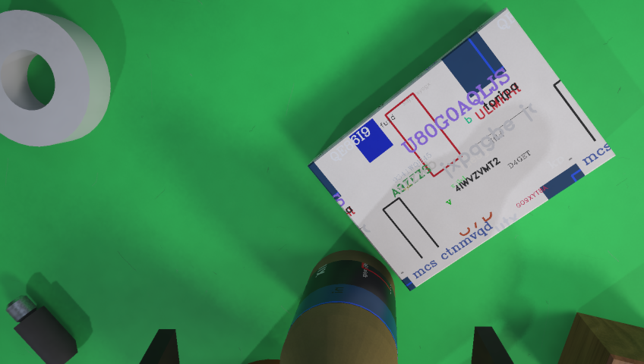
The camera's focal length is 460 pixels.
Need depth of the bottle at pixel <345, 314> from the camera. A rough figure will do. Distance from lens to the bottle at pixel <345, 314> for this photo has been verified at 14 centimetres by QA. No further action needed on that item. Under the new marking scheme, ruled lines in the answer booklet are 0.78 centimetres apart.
It's 14 centimetres, as stated.
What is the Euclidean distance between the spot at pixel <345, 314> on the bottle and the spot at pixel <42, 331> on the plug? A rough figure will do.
Straight line: 15 centimetres.
